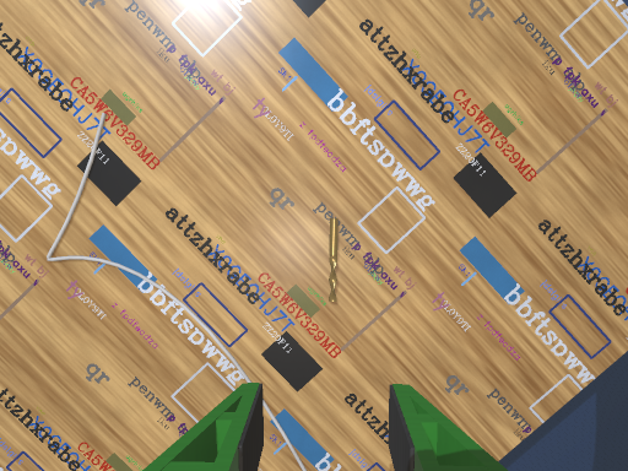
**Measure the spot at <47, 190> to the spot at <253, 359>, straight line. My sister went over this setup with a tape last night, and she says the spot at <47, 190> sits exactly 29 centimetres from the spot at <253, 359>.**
29 centimetres

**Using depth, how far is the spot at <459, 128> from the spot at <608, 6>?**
19.5 centimetres

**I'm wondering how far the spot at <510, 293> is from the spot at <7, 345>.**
56.2 centimetres

